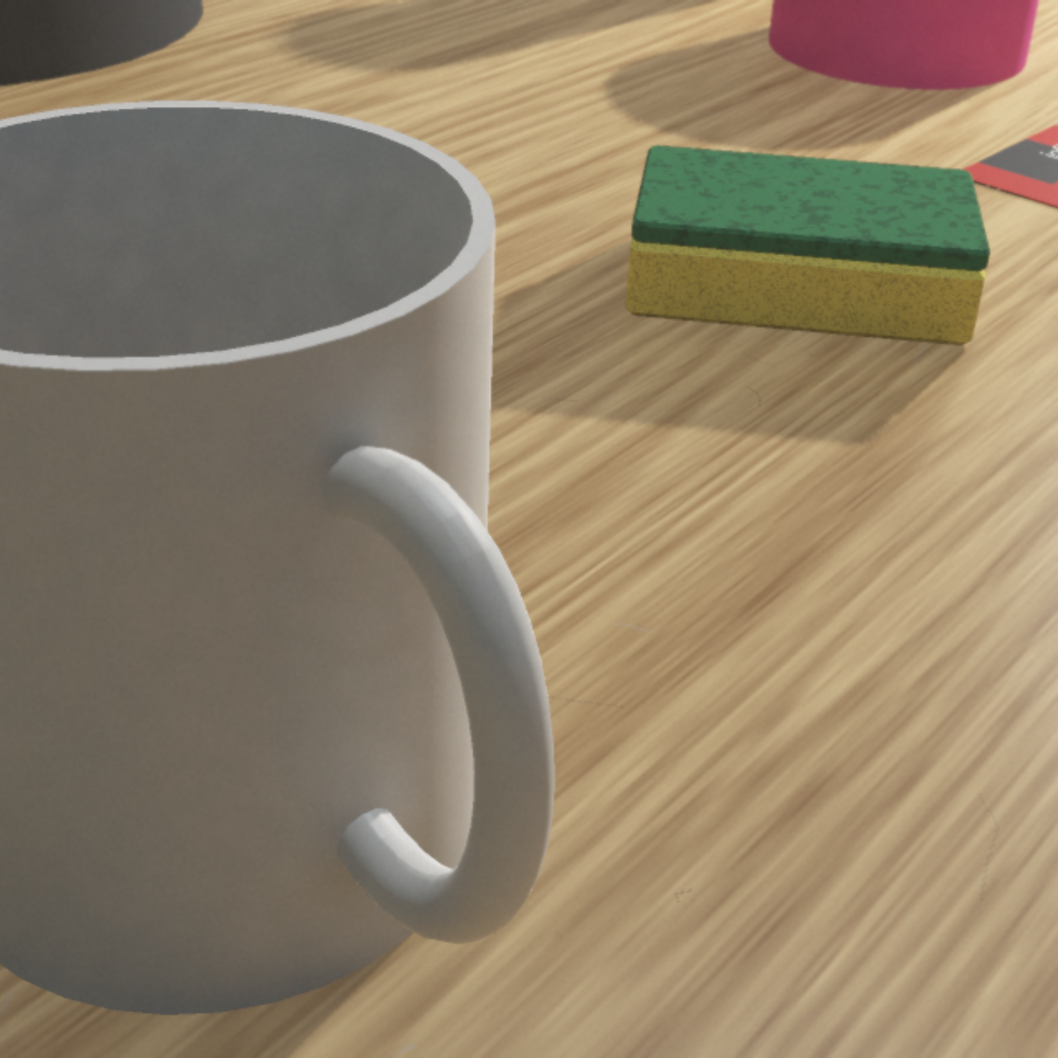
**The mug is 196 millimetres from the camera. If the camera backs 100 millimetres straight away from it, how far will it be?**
296 millimetres

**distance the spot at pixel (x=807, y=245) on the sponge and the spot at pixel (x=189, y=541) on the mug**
266 millimetres

